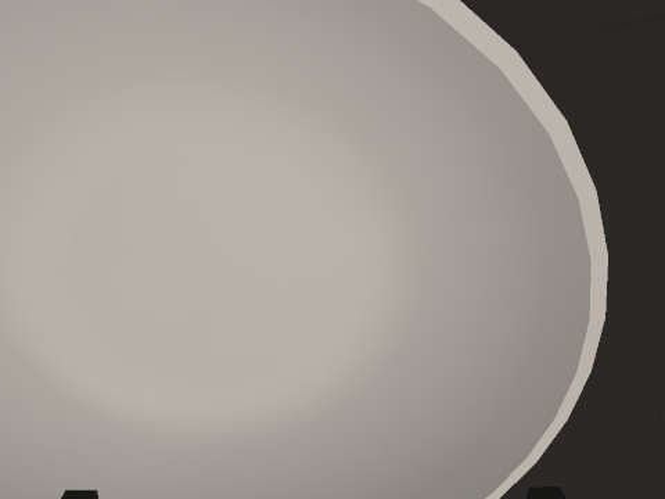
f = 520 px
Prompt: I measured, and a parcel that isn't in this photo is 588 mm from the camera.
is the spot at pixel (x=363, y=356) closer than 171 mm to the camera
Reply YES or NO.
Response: YES

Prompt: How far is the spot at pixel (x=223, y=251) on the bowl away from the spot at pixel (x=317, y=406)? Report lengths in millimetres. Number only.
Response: 55

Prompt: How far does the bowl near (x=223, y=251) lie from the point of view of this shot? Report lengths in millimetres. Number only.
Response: 126

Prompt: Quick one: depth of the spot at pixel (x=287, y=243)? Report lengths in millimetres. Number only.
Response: 126

